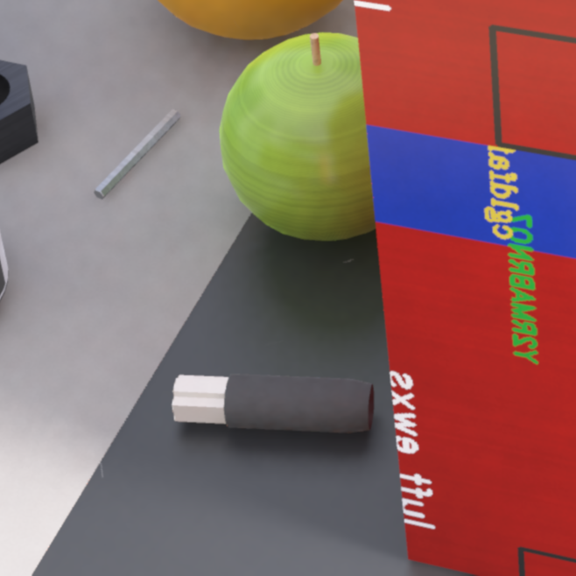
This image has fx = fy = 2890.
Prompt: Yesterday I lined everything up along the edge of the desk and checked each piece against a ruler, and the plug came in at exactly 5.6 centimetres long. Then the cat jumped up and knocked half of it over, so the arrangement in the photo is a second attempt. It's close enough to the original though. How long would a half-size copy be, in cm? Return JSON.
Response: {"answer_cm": 2.8}

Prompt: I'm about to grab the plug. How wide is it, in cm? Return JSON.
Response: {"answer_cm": 1.5}

